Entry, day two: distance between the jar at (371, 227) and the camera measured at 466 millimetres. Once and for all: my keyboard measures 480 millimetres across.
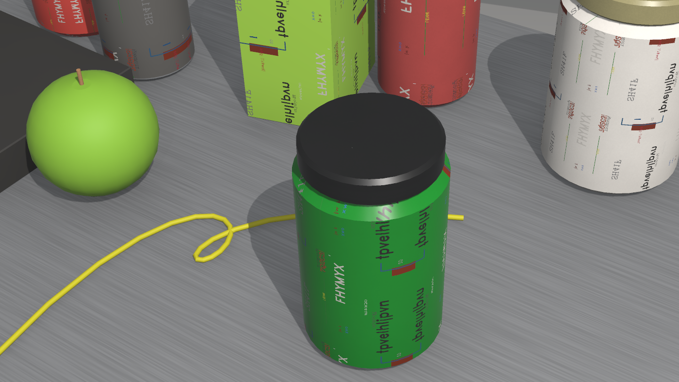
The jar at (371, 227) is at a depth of 466 millimetres.
